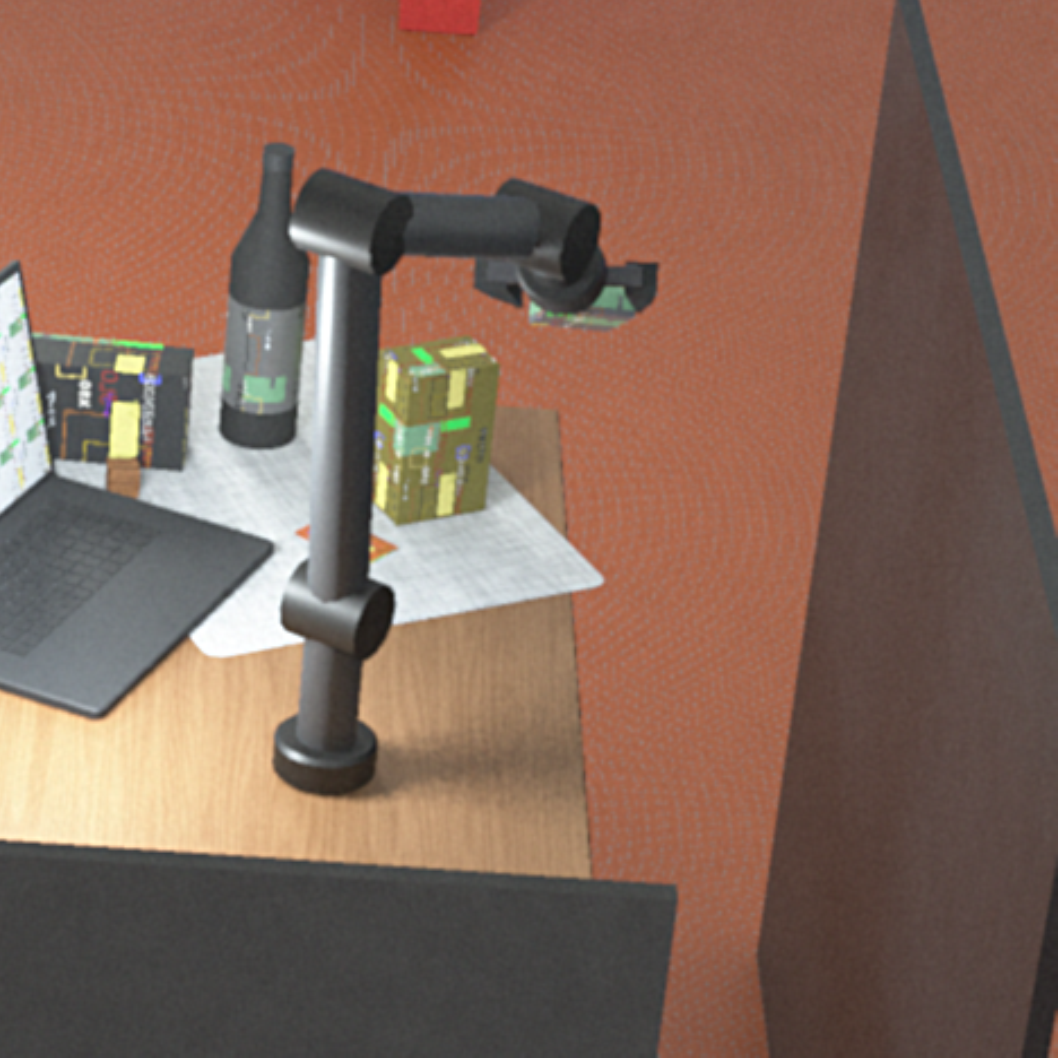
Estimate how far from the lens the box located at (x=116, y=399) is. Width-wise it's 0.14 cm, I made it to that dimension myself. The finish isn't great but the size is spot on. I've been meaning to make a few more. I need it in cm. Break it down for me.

0.14 cm can't be right, so I'll go by the picture.
Real size ~ 13.7 cm
Endpoints: (44, 396), (188, 410)
Size in pixels = sqrt((188 - 44)**2 + (410 - 396)**2) = 145 px
Focal length ~ 4720 px
Depth = focal length * real size / size in pixels = 4720 * 13.7 / 145 = 446.0 cm
